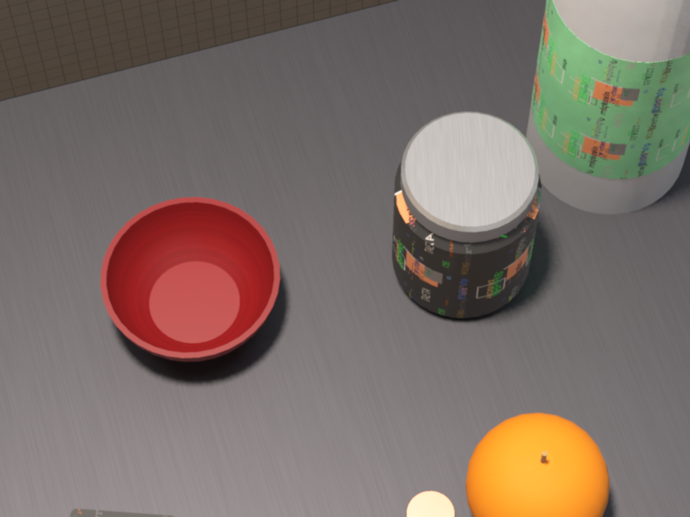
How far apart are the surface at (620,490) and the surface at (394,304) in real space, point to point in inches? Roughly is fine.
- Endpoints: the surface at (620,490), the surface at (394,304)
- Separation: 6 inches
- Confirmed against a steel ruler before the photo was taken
6 inches

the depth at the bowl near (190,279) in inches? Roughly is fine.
about 42 inches

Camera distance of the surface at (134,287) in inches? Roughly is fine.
about 42 inches

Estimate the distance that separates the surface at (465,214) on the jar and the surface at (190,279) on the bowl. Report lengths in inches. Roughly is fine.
about 7 inches

